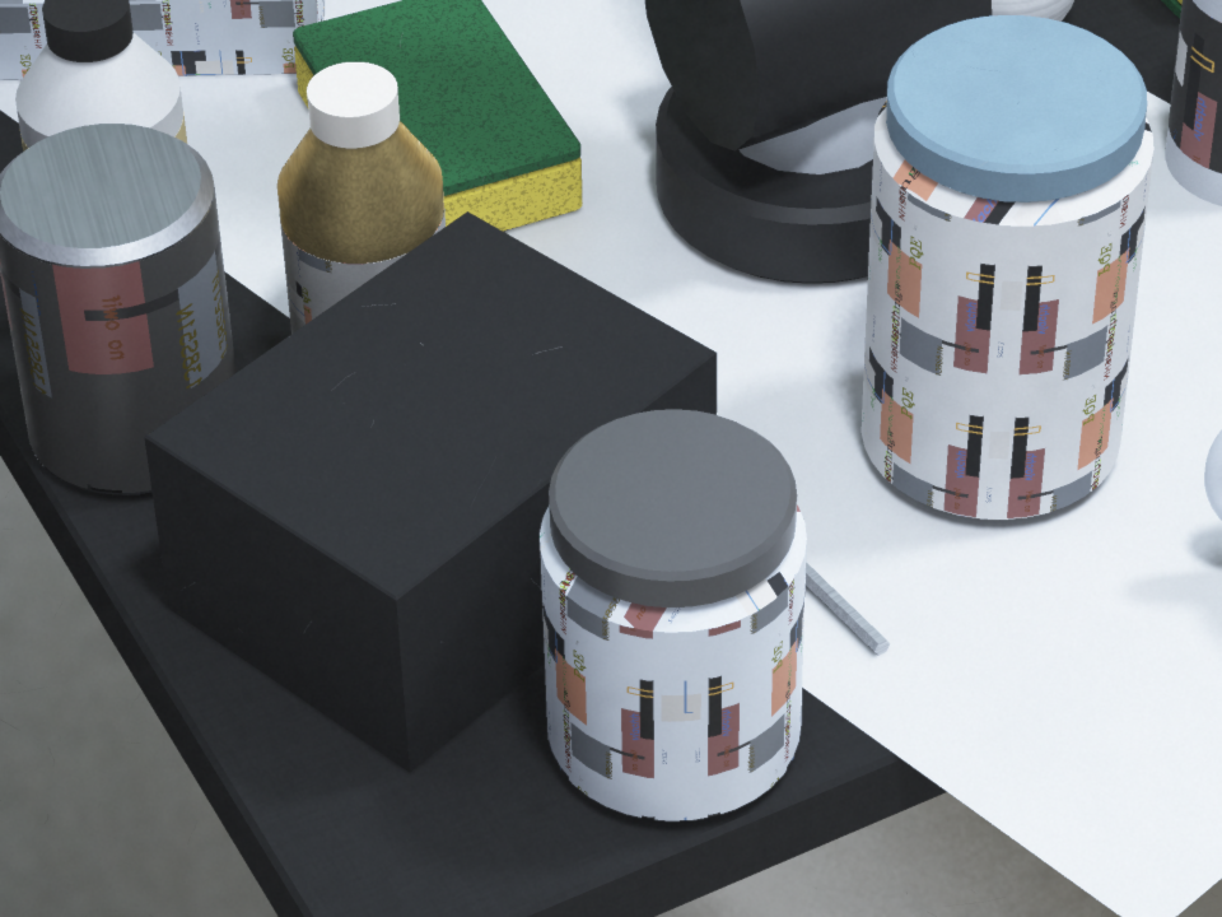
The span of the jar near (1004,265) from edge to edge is 3 in.
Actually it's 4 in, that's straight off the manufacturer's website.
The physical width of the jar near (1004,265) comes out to 4 in.
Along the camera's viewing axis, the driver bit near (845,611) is 53 in out.
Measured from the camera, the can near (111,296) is 53 in away.
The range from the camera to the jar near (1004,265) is 51 in.
